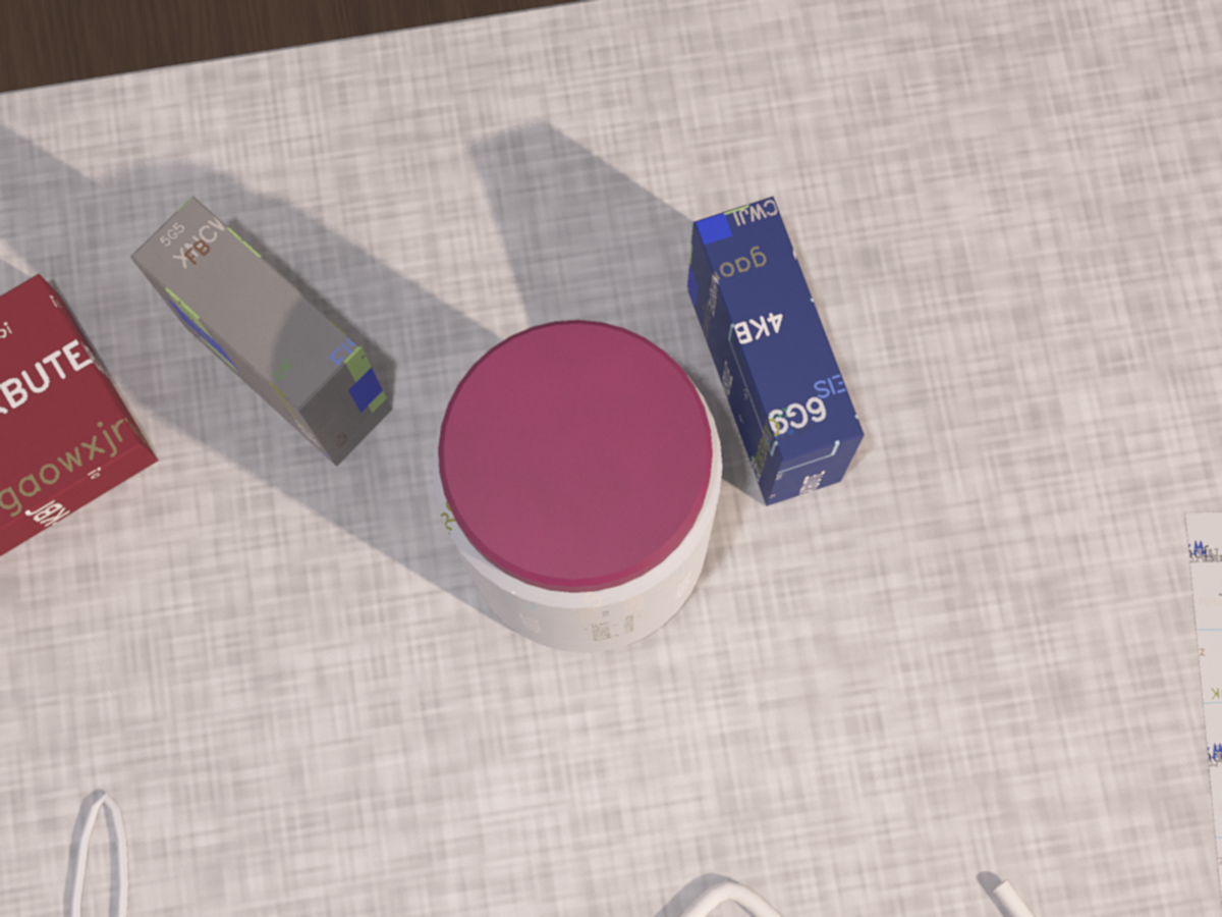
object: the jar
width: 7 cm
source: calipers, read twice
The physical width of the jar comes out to 7 cm.
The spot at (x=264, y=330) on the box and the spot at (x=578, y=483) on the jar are 11 cm apart.
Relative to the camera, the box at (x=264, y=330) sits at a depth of 48 cm.
